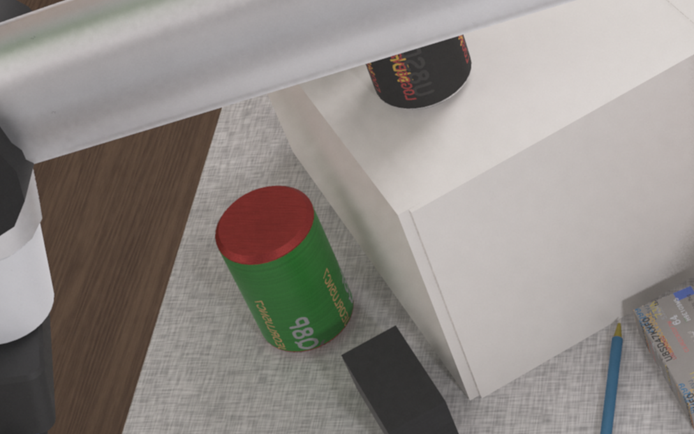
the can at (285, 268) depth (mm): 1136
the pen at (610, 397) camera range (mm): 1090
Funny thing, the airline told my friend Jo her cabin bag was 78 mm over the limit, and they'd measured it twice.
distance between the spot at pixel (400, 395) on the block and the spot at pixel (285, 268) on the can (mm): 122
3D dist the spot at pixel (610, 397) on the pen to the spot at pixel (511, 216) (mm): 152
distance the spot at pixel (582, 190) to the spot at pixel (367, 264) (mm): 247
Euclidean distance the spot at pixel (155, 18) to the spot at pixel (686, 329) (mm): 519
